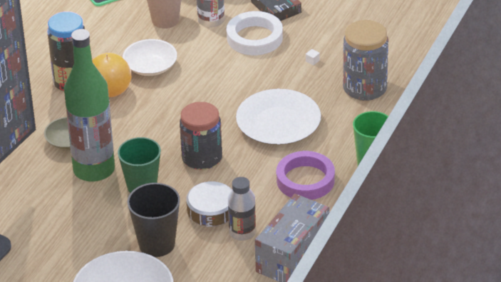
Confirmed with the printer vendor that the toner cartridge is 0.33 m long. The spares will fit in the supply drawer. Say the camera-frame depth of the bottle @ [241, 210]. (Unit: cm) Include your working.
True span ≈ 4.5 cm
Edges: (228, 209), (254, 208)
Span in the image = √((254 − 228)² + (209 − 208)²) = 26 px
Focal length ≈ 1860 px
Depth = focal length × true span / span in the image = 1860 × 4.5 / 26 = 321.9 cm
